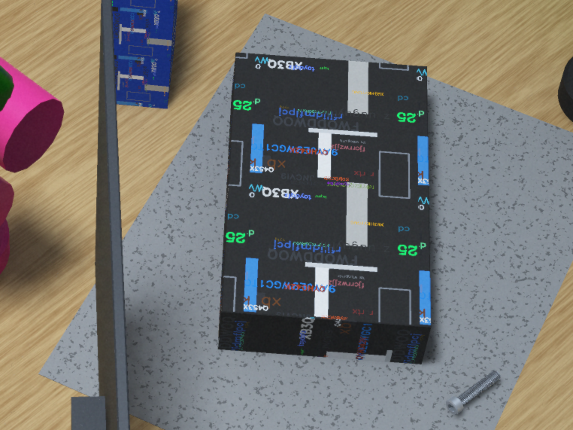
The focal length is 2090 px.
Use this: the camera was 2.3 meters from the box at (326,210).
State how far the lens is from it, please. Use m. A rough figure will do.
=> 2.3 meters
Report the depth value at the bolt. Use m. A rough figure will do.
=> about 2.2 meters
